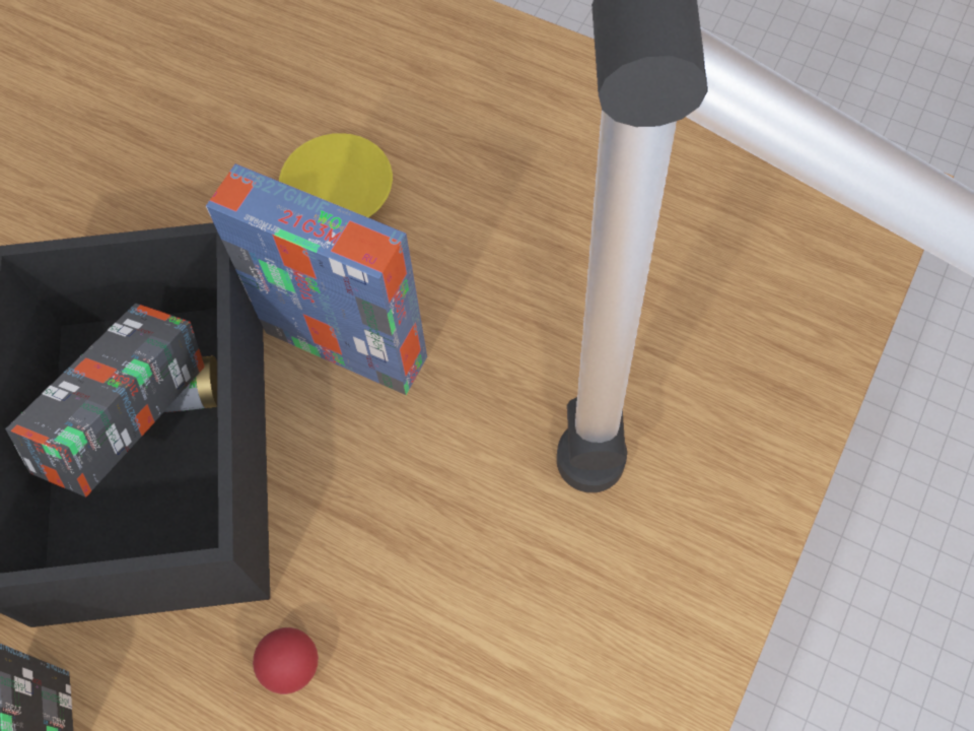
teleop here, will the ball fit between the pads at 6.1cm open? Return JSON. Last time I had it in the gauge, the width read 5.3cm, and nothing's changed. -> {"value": true}
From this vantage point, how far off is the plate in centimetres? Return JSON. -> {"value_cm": 113.3}
